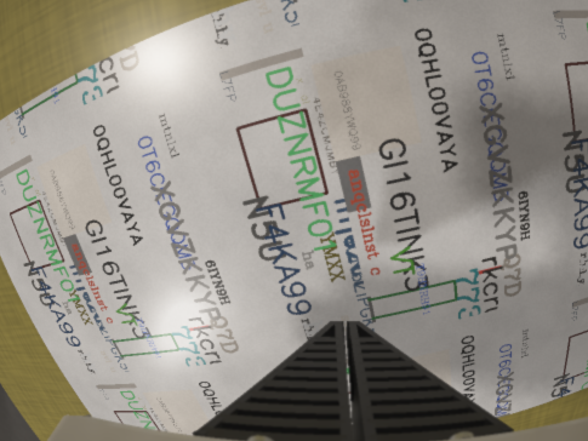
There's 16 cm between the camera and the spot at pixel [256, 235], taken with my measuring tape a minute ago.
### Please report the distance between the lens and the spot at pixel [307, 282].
approximately 16.5 cm

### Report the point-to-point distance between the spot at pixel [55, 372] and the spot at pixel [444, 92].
approximately 27.4 cm

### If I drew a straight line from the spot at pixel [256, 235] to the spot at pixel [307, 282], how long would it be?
approximately 3 cm

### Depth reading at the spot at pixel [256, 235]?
16 cm

